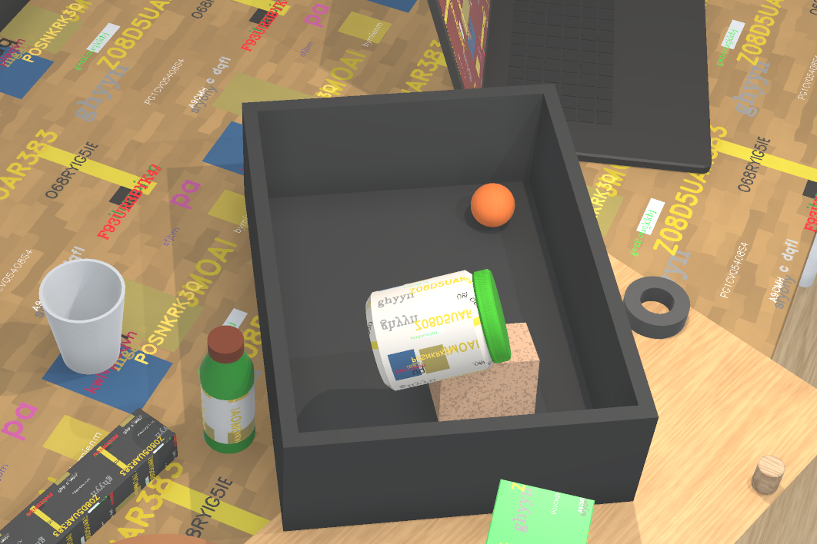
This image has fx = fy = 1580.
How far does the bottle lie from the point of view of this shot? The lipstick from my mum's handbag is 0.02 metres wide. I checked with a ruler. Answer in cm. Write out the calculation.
Actual size ≈ 4.4 cm
Edge pixels: (201, 390), (254, 388)
Size in pixels = √((254 - 201)² + (390 - 388)²) = 53 px
Depth = focal length · actual size / size in pixels = 1580 · 4.4 / 53 = 131.2 cm
